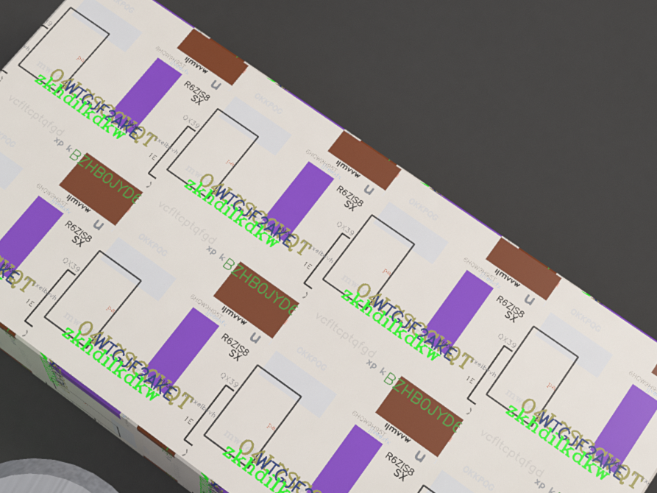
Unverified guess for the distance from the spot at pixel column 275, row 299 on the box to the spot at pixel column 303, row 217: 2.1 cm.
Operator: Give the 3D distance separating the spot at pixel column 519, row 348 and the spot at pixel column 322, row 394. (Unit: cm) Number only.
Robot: 5.9
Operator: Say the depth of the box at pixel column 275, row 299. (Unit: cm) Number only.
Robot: 40.6
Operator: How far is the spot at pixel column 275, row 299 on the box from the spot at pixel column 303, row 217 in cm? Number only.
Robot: 2.7
